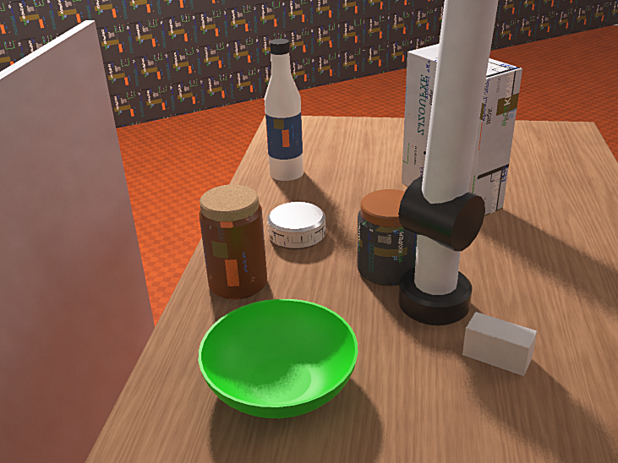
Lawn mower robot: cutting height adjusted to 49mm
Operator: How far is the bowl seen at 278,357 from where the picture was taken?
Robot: 752mm.
